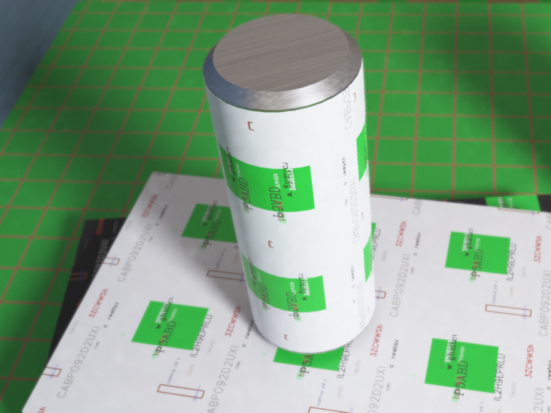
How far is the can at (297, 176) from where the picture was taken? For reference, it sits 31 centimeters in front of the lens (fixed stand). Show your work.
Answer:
Distance = 31.0 cm (as stated)
Answer: 31.0 cm
